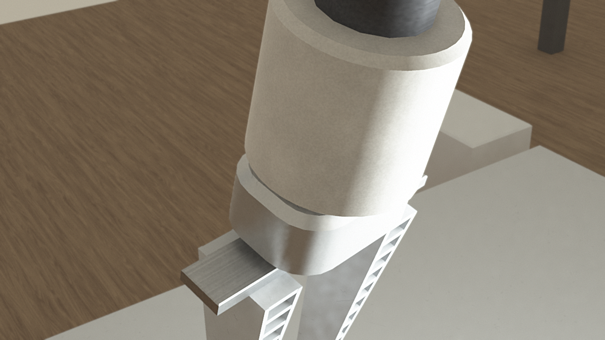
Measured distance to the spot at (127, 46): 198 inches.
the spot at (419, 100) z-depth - 13 inches
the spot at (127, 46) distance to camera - 198 inches
